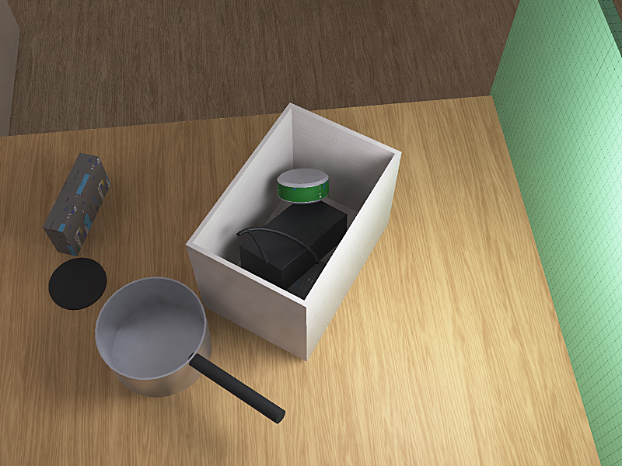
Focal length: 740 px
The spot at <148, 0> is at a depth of 276.1 centimeters.
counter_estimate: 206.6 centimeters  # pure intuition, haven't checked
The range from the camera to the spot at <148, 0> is 276.1 centimeters.
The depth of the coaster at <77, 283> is 127.4 centimeters.
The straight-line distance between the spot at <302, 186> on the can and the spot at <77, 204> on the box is 39.1 centimeters.
